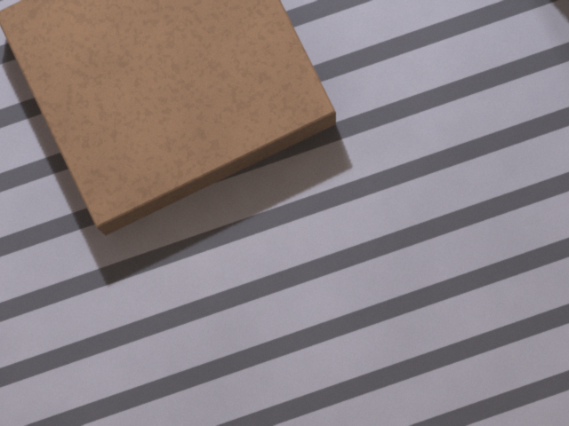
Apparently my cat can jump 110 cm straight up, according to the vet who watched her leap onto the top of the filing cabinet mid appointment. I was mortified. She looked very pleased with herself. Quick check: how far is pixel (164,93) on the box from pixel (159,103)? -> 0.5 cm.
